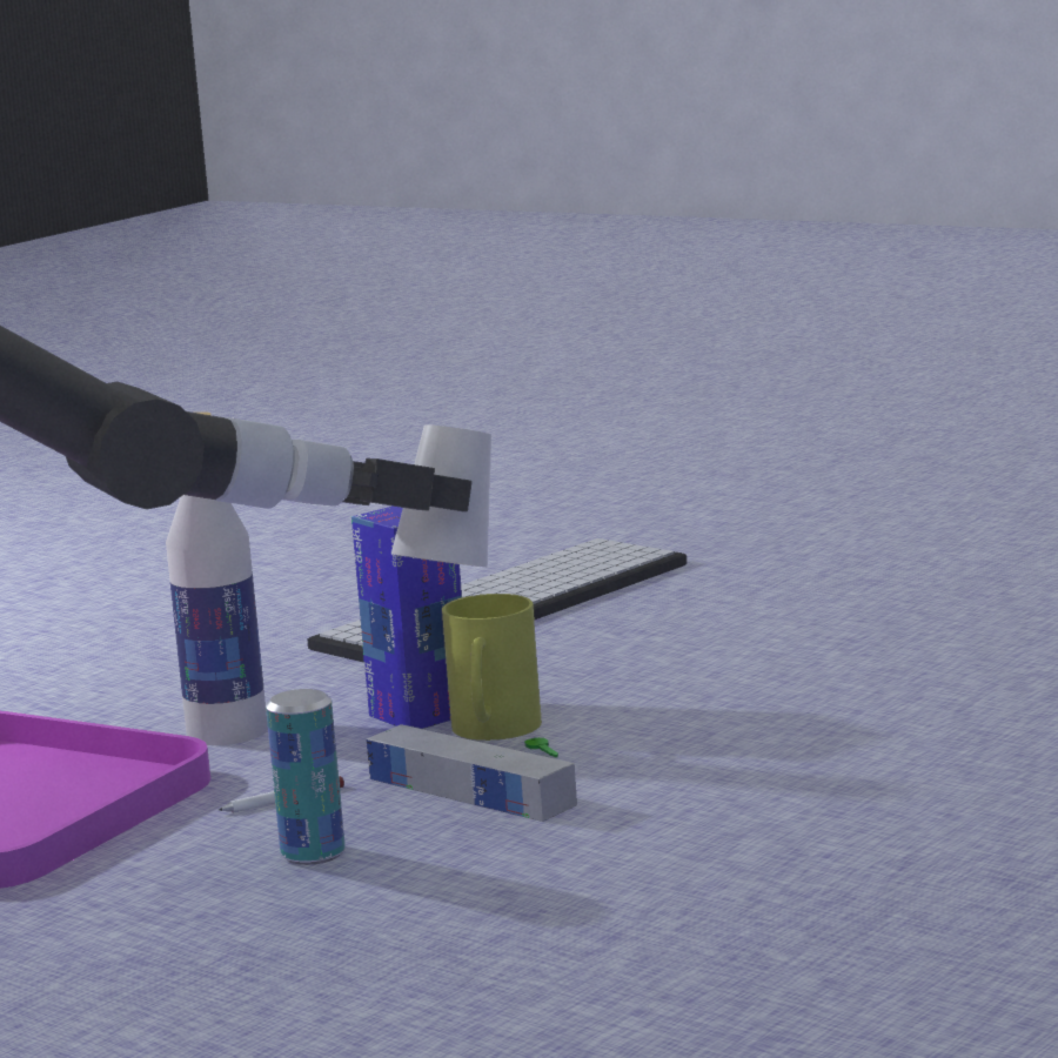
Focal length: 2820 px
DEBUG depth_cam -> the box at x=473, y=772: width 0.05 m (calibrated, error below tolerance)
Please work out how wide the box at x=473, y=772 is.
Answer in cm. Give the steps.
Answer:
Physical size = 5.0 cm (your figure)
Answer: 5.0 cm
